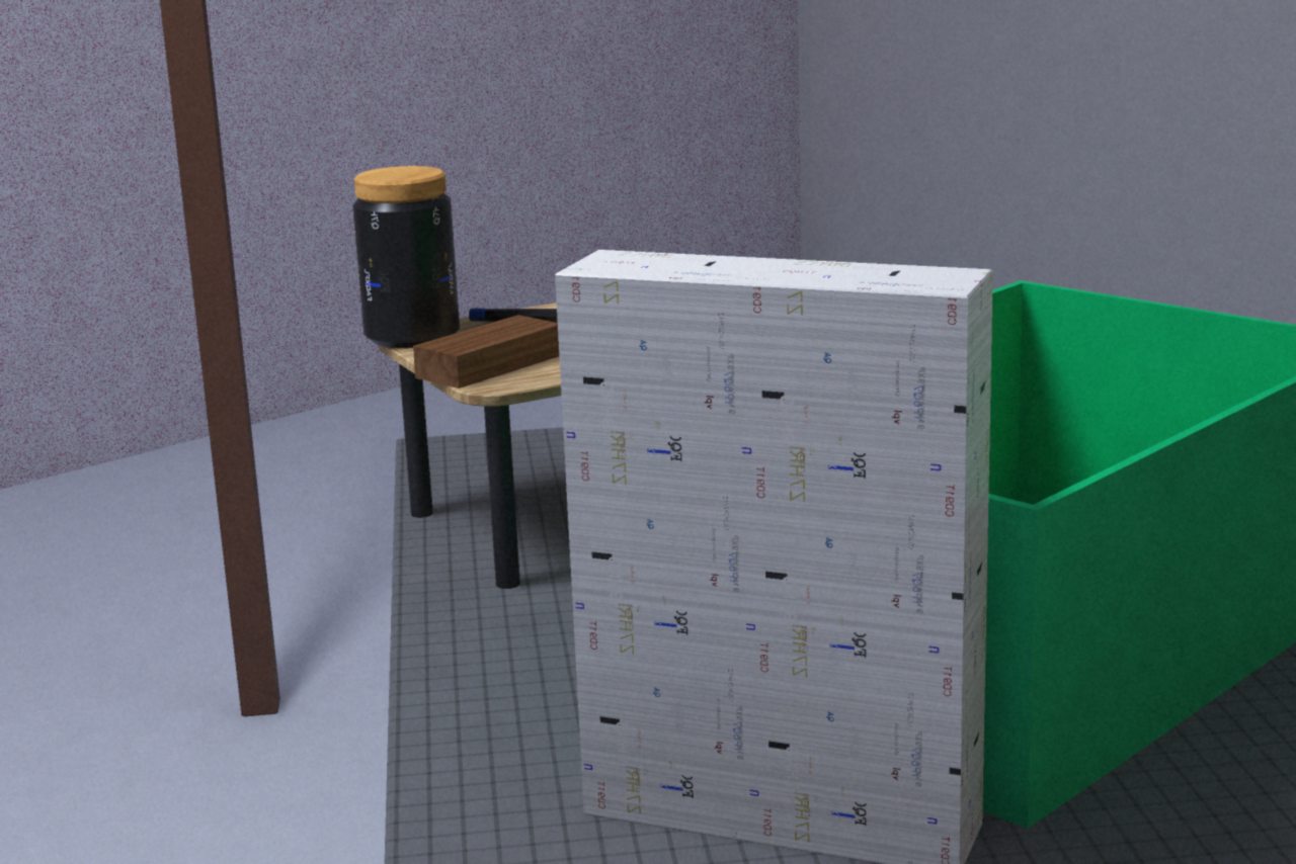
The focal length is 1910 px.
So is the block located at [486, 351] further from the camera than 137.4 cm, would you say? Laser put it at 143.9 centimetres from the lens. Yes.
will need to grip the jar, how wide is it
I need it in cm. Approximately 7.7 cm.
